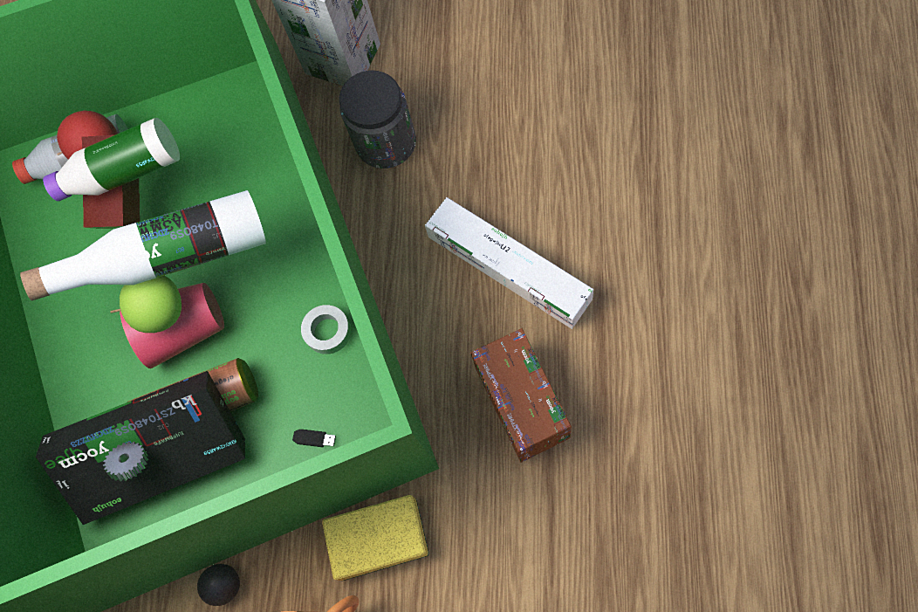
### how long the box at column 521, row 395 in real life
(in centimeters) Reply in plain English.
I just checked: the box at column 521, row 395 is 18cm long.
Based on your figure, 18cm.

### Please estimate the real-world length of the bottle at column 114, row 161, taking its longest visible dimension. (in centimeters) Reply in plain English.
It's 19.7cm long.

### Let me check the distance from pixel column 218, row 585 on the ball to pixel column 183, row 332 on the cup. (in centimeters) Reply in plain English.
38.2cm

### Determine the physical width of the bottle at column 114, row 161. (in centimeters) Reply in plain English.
6.7cm wide.

